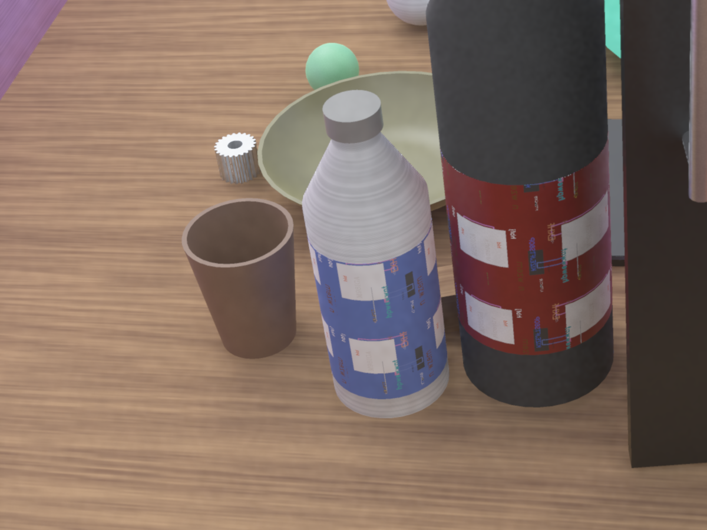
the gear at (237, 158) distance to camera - 107cm
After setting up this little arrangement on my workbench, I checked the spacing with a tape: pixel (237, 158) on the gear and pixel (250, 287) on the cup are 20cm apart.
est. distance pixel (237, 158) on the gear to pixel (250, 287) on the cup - 20cm
